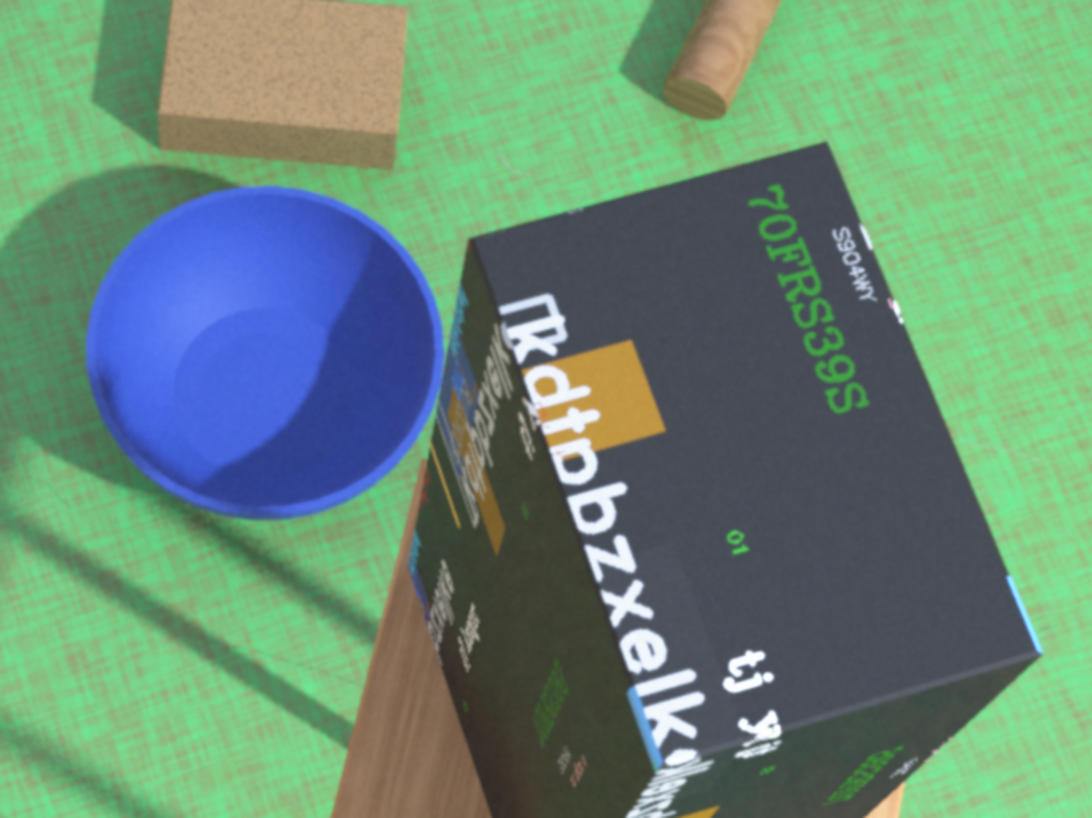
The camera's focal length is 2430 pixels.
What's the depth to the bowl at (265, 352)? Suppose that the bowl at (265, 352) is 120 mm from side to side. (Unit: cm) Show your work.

True span = 12.0 cm (from the question)
Endpoints: (143, 473), (386, 231)
Apparent span = √((386 − 143)² + (473 − 231)²) = 343 px
Distance from the camera = focal length × true span / apparent span = 2430 × 12.0 / 343 = 85.0 cm
